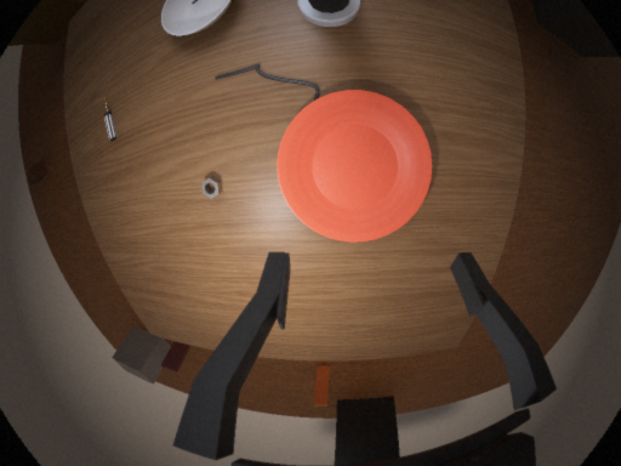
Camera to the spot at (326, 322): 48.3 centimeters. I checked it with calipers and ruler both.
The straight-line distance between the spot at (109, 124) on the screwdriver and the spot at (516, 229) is 209.2 centimeters.
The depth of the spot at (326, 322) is 48.3 centimeters.
